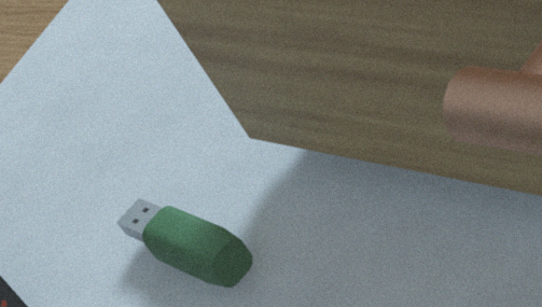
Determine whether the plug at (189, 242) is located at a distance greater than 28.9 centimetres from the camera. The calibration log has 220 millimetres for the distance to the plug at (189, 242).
nope
